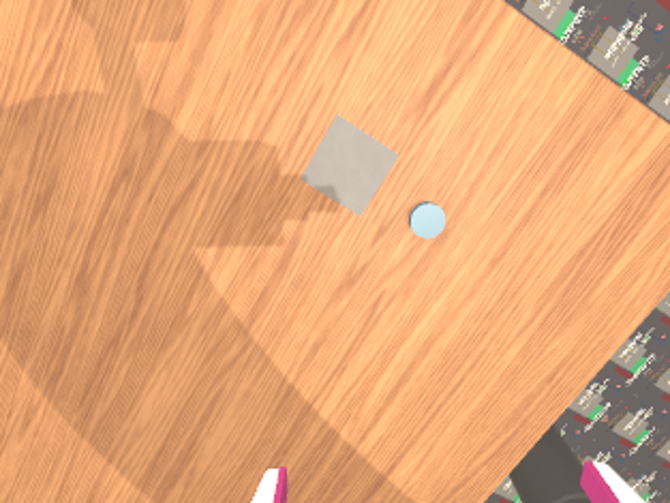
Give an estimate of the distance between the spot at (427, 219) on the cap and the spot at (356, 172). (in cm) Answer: 7.3 cm
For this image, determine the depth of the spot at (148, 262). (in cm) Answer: 39.1 cm
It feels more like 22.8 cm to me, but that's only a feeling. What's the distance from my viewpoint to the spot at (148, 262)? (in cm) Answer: 39.1 cm
